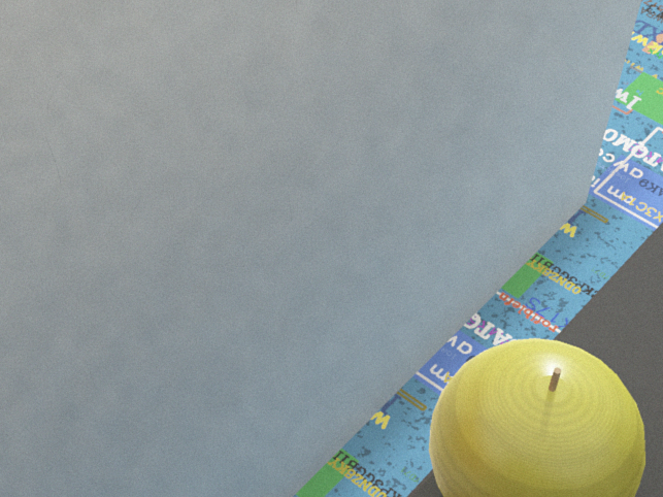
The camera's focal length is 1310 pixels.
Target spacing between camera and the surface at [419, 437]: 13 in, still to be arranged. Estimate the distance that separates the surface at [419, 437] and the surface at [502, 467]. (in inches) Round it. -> 43 in or so.
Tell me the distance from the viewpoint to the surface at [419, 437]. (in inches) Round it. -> Roughly 59 in from the viewpoint.
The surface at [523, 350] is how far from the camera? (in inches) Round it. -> Its depth is about 18 in.
